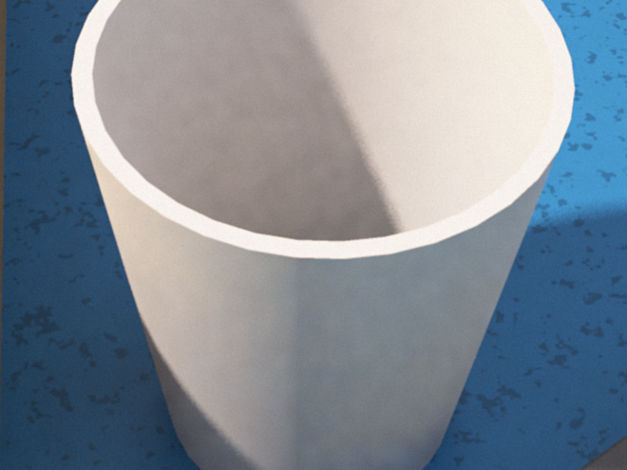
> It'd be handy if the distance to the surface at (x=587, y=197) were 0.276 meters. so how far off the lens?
0.362 meters.
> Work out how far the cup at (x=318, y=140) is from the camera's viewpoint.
0.317 meters.
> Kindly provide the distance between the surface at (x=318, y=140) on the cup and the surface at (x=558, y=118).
0.069 meters.
